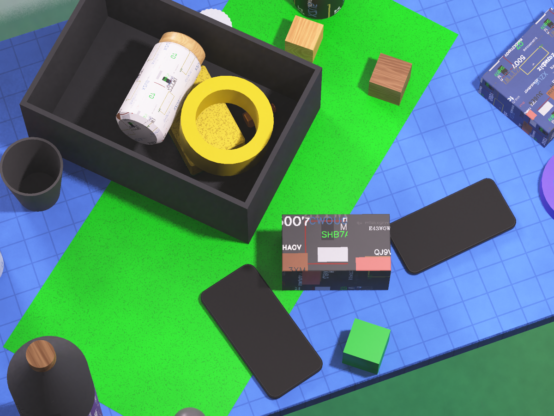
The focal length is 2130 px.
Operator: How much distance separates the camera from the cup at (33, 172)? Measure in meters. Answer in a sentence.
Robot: The cup at (33, 172) sits 2.6 meters from the camera.
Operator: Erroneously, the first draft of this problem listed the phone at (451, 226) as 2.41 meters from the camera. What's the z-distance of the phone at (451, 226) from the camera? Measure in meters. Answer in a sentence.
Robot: In camera coordinates, the phone at (451, 226) has a depth of 2.57 meters.
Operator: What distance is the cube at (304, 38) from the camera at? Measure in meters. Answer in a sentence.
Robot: The distance between the lens and the cube at (304, 38) is 2.63 meters.
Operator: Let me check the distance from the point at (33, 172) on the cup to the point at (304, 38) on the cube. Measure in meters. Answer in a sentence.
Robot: The straight-line distance between the point at (33, 172) on the cup and the point at (304, 38) on the cube is 0.37 meters.
